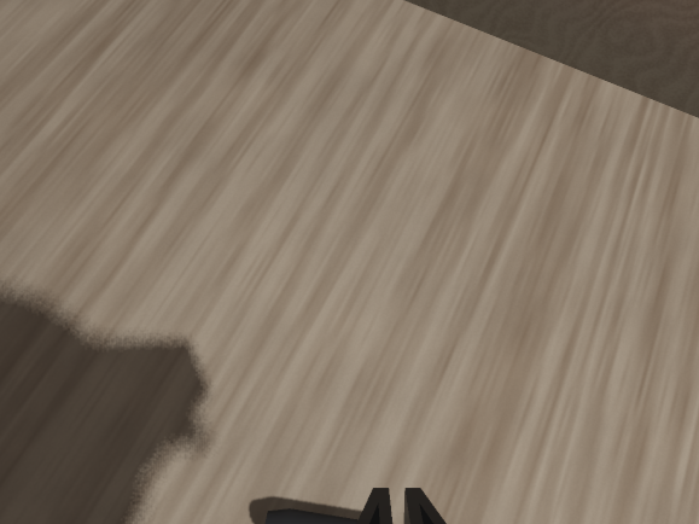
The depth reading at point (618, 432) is 273 mm.
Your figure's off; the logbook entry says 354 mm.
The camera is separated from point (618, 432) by 354 mm.
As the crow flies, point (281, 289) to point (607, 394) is 172 mm.
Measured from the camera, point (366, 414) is 346 mm away.
